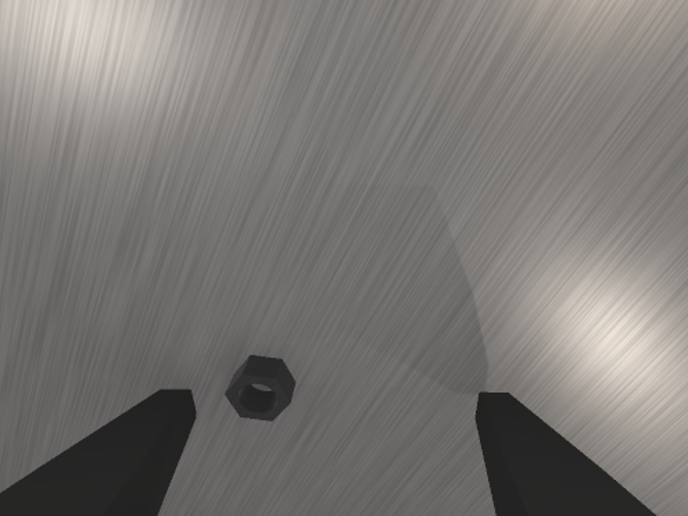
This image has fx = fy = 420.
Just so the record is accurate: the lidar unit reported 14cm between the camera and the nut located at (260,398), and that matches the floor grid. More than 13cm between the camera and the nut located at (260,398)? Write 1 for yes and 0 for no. 1
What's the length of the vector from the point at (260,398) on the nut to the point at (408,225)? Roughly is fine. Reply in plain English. Going straight from the point at (260,398) on the nut to the point at (408,225) covers 7cm.
